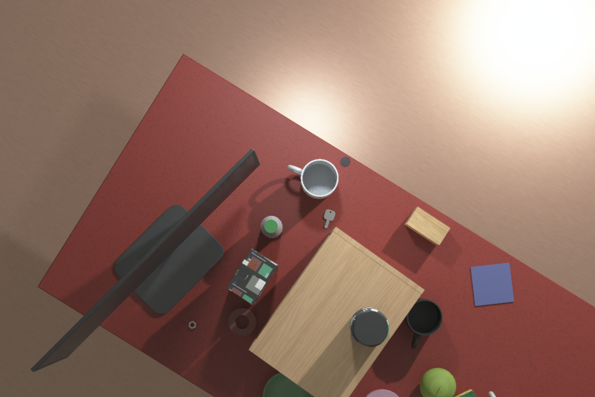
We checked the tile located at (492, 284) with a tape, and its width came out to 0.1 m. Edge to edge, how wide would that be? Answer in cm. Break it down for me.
Actual size ≈ 10.0 cm (as stated)
There's nothing to calculate: the width is 10.0 cm.
